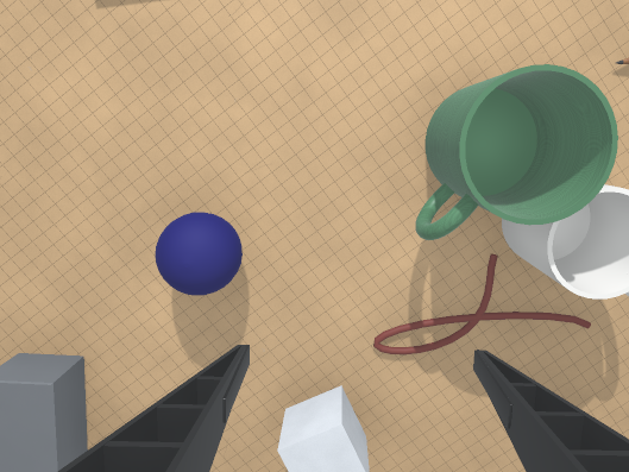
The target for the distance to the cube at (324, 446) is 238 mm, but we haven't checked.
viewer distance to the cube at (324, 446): 327 mm
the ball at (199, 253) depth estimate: 294 mm
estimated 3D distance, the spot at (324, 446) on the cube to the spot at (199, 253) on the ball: 159 mm
